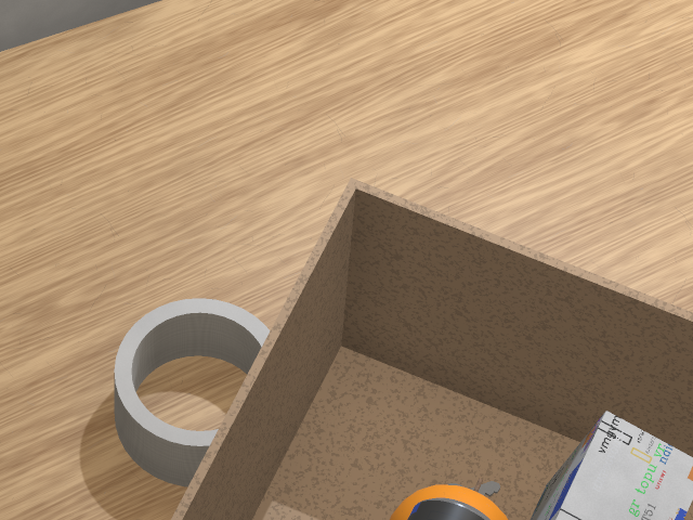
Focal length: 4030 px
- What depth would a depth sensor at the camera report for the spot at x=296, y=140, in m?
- 2.38 meters
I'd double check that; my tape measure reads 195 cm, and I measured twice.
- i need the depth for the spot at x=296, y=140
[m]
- 1.95 meters
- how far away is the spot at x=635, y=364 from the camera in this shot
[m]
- 1.79 meters
